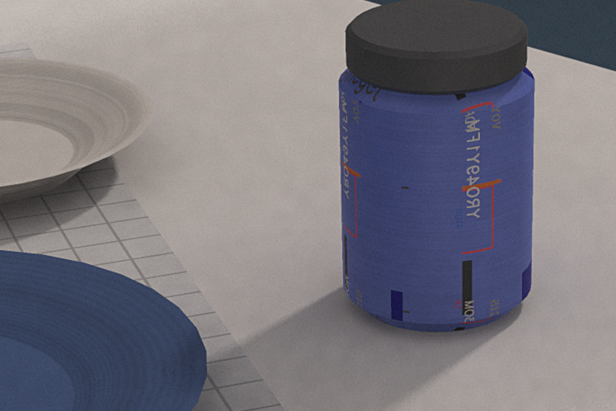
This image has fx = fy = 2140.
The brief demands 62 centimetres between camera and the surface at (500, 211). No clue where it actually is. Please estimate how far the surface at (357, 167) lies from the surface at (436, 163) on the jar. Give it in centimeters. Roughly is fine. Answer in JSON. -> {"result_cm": 3}
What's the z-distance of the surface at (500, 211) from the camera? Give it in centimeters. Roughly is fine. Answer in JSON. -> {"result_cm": 72}
